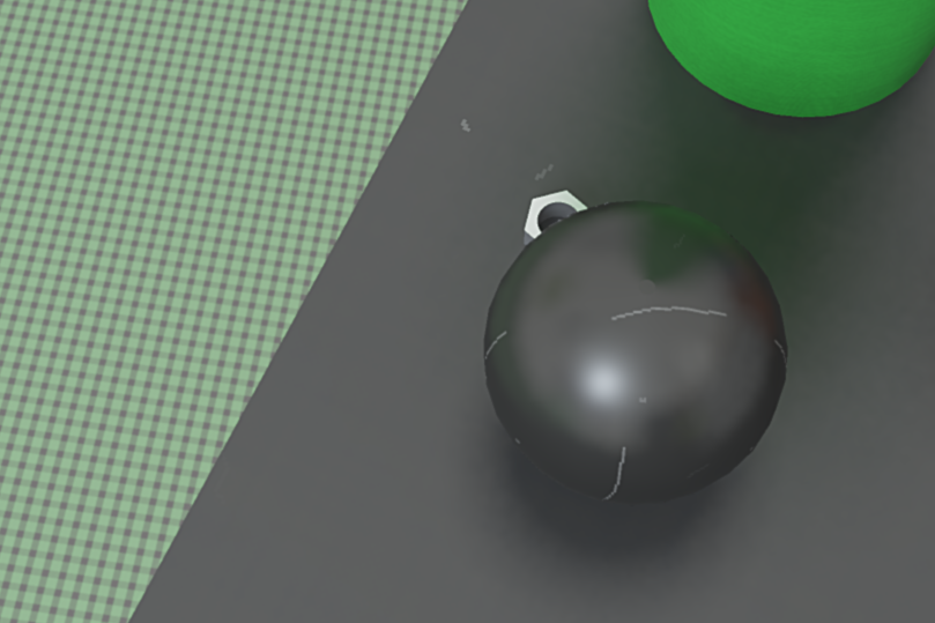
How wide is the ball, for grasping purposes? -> I'd say 4.1 centimeters.
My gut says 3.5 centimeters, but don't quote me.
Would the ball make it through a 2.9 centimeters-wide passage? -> nope
